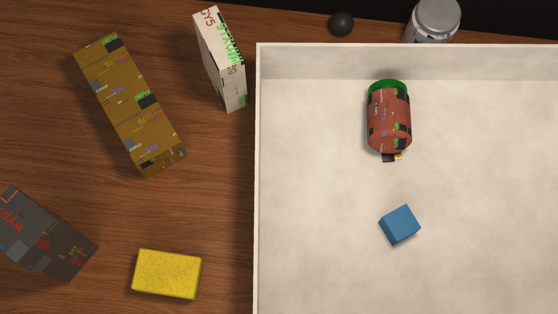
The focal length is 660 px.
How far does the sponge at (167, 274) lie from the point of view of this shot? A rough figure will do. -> Around 93cm
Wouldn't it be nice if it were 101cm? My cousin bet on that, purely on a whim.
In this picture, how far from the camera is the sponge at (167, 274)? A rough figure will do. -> Around 93cm
